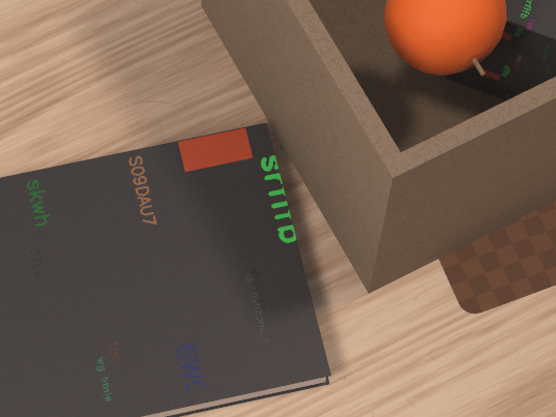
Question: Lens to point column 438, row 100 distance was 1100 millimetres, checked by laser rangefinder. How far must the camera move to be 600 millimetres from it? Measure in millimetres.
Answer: 500

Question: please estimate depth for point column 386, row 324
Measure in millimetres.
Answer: 1058

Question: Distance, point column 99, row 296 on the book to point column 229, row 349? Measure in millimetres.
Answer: 71

